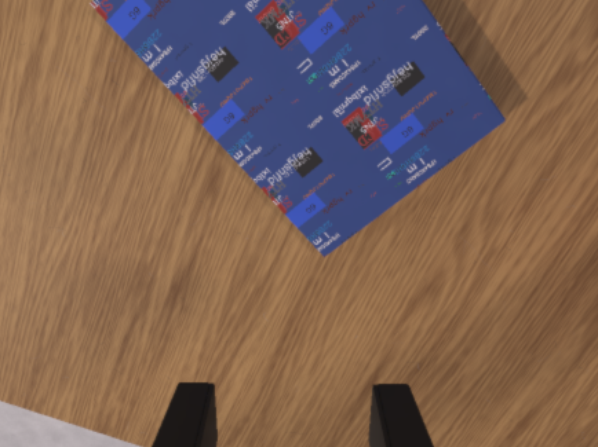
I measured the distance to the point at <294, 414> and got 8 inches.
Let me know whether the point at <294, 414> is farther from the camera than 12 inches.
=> no
